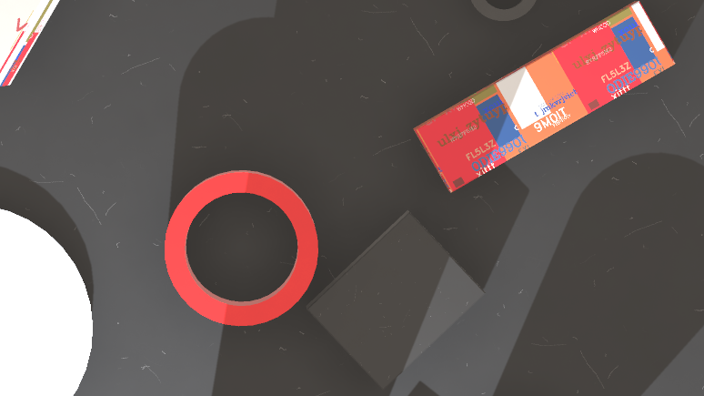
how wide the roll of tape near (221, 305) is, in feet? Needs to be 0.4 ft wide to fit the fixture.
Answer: ~0.3 ft
